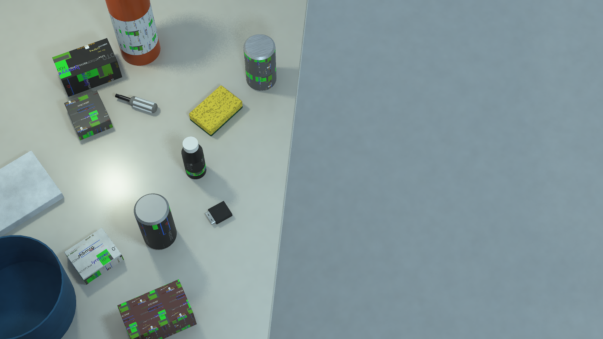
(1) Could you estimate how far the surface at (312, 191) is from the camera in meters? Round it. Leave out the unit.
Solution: 2.7
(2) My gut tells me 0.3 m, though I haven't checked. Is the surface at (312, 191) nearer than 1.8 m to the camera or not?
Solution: no
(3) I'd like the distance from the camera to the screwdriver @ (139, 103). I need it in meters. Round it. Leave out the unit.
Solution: 1.8
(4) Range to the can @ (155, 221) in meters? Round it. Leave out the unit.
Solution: 1.6
